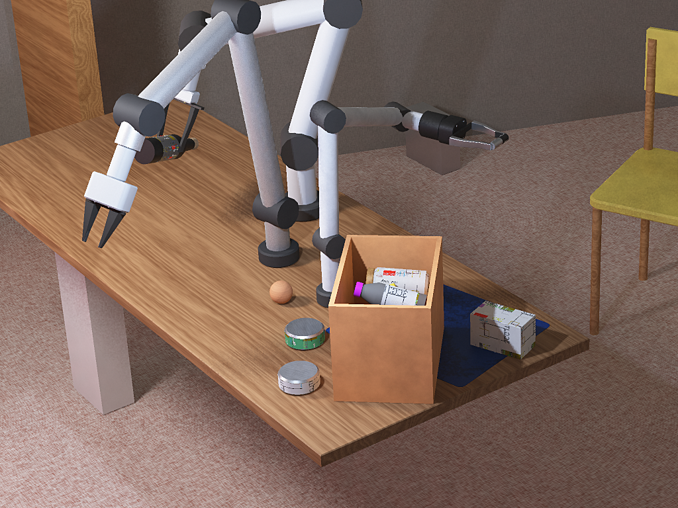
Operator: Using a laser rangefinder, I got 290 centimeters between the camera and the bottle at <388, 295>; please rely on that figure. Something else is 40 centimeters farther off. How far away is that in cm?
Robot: 330 centimeters
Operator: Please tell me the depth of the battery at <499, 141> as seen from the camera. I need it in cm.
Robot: 329 centimeters
